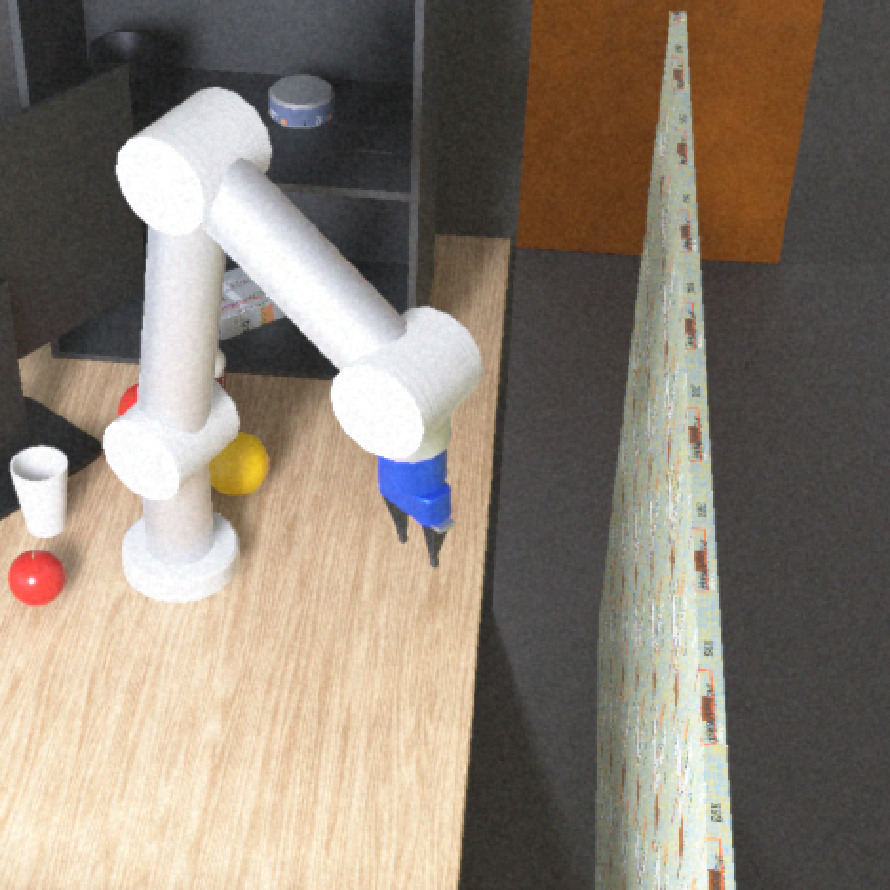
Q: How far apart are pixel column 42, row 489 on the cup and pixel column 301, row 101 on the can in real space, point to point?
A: 0.61 m.
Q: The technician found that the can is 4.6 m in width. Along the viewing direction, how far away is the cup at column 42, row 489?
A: 2.25 m.
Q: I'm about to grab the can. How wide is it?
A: 4.6 m can't be right. It looks like about 0.08 m.
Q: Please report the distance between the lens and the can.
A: 2.44 m.
